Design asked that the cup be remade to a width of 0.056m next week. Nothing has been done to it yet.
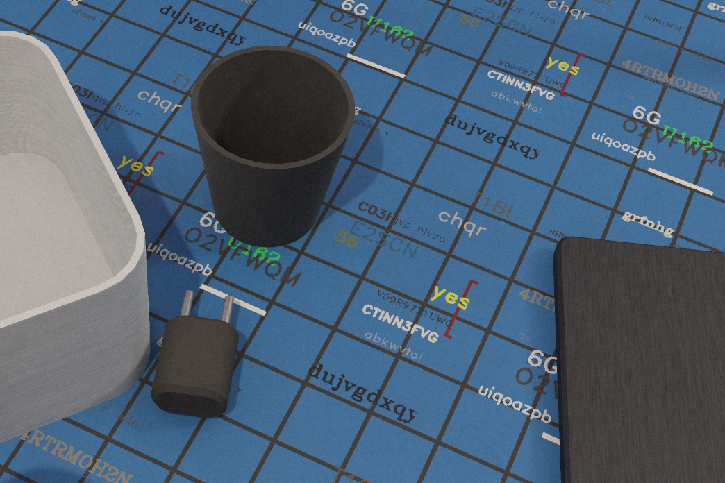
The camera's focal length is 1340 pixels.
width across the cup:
0.07m
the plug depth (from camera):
0.59m
